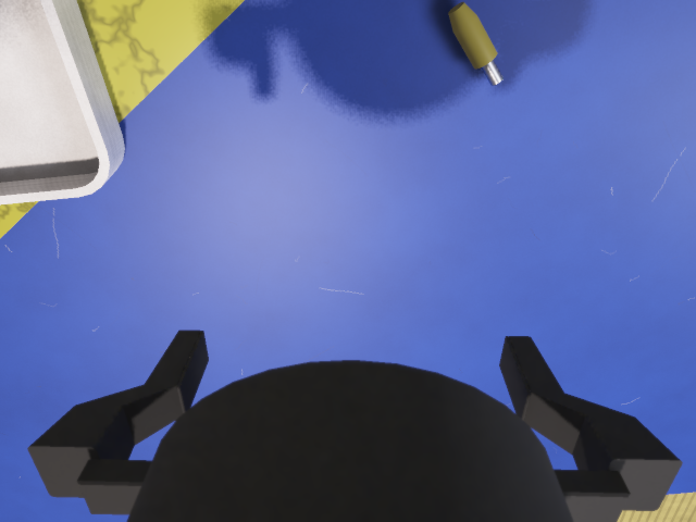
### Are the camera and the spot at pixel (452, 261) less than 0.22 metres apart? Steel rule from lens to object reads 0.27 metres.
no

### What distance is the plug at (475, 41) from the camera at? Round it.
0.2 metres

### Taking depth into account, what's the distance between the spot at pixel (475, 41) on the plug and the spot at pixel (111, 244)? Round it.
0.2 metres

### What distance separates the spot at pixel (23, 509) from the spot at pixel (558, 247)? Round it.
0.42 metres

